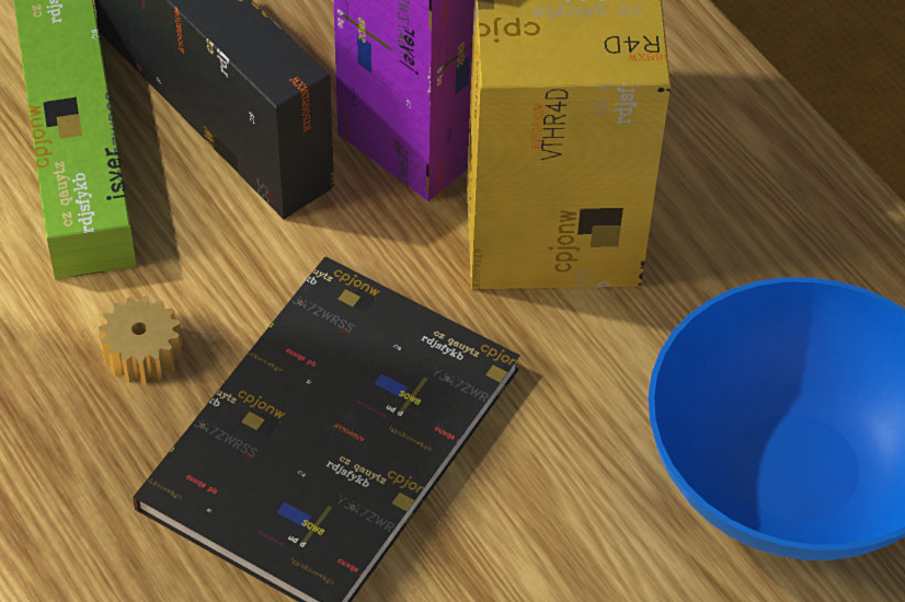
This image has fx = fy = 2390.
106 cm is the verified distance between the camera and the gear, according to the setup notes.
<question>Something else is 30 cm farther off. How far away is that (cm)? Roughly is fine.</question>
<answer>It works out to 136 cm.</answer>
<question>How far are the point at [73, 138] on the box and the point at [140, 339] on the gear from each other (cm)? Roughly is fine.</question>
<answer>Straight line: 11 cm.</answer>
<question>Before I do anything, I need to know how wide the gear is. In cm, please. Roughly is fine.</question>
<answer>4 cm wide.</answer>
